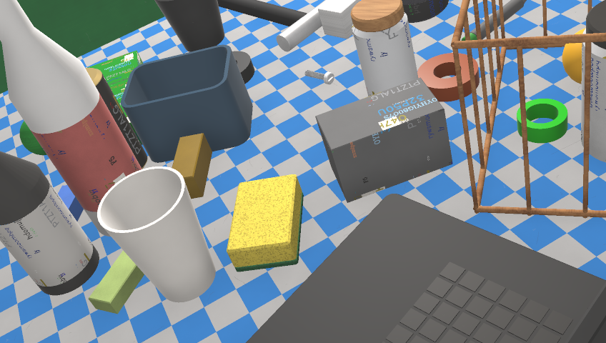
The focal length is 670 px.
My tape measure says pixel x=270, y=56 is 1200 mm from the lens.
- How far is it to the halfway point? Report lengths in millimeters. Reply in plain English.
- It works out to 600 mm.
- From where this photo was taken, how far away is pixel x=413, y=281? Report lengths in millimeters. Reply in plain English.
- The camera is 736 mm from pixel x=413, y=281.
